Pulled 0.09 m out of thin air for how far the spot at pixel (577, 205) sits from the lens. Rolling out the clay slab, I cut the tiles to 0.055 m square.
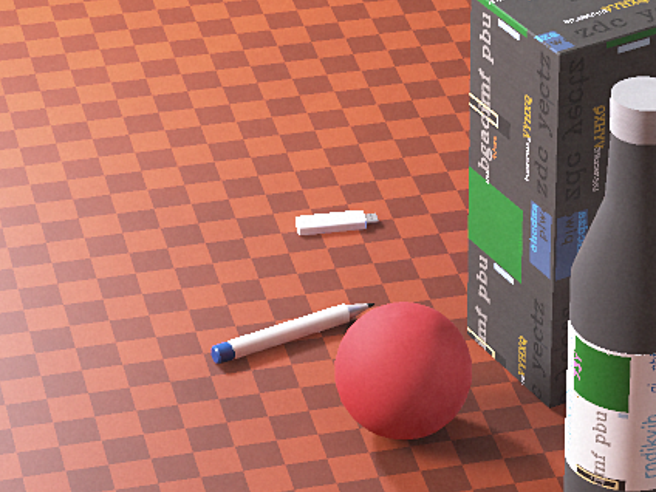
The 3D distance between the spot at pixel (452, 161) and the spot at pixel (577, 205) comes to 0.27 m.
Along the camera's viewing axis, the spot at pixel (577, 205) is 1.51 m out.
